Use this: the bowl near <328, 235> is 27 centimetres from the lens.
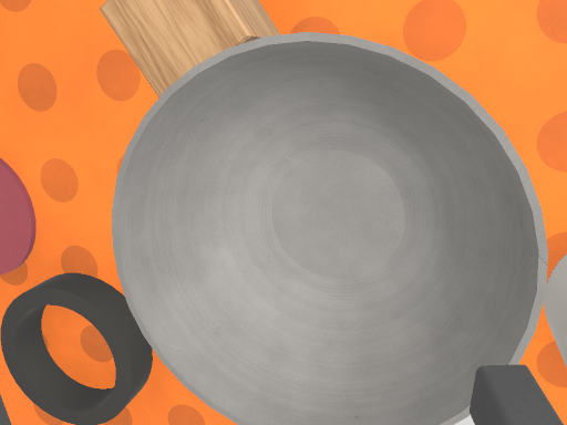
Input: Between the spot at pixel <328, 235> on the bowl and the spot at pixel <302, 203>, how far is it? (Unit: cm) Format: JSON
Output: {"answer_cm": 2.2}
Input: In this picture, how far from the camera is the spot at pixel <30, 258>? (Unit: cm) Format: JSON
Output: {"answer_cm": 33.9}
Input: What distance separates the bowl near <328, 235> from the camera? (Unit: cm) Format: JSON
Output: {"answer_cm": 27}
